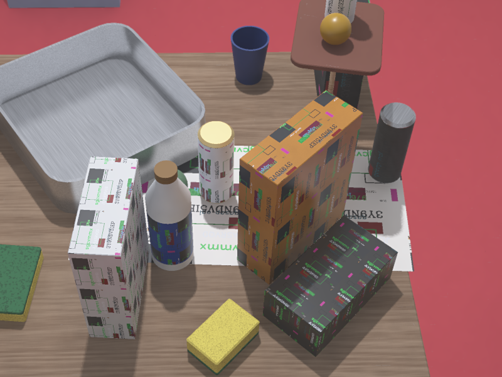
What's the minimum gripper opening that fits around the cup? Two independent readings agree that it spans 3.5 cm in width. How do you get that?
True span ~ 3.5 cm (as stated)
So the width is 3.5 cm.
